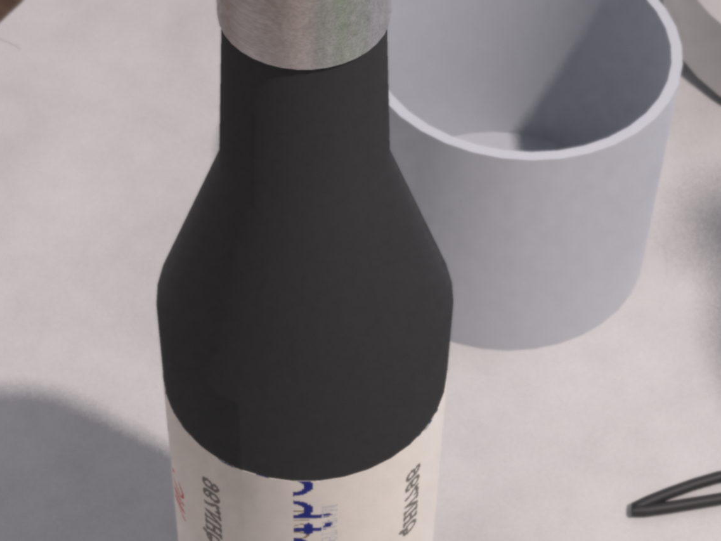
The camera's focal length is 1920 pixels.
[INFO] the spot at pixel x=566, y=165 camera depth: 0.5 meters.
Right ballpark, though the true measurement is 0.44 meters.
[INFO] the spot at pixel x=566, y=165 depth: 0.44 meters.
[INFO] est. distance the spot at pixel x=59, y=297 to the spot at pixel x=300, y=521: 0.17 meters.
